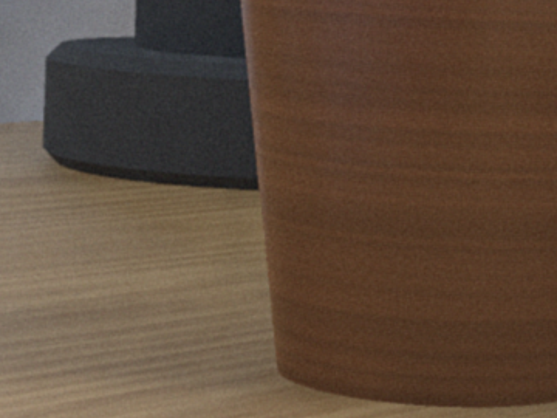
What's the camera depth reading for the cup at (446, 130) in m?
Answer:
I'd estimate 0.402 m.
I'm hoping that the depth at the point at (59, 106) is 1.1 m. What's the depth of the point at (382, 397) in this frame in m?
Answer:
Estimated at 0.416 m.
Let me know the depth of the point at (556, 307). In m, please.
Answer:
It's roughly 0.416 m from the lens.
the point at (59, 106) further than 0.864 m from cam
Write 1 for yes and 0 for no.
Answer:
0
